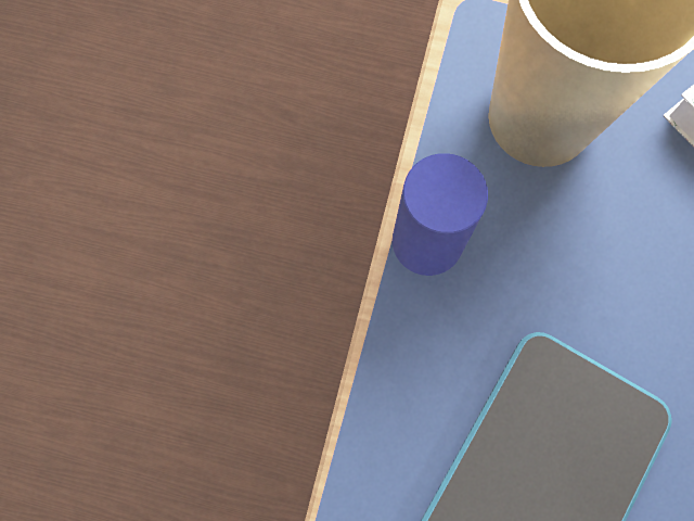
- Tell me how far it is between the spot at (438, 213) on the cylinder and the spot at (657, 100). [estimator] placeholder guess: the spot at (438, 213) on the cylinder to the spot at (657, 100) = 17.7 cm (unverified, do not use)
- 16 cm
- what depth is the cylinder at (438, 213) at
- 32.1 cm
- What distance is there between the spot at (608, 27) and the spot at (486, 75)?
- 6.8 cm
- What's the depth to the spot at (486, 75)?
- 41.1 cm
